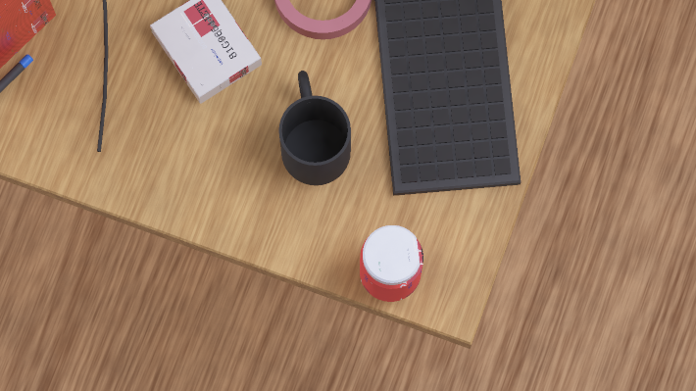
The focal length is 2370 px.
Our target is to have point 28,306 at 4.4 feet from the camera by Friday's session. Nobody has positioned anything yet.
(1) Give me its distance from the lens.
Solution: It's 10.2 feet away.
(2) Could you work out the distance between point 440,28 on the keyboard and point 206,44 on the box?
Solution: approx 0.8 feet
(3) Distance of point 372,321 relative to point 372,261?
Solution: ~2.7 feet
